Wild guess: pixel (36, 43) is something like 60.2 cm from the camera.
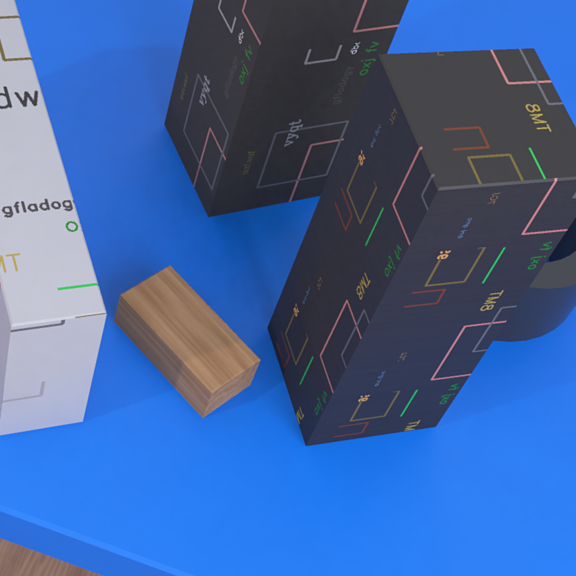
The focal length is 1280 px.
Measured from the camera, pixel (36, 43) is 71 cm away.
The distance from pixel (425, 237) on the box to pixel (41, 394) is 18.3 cm.
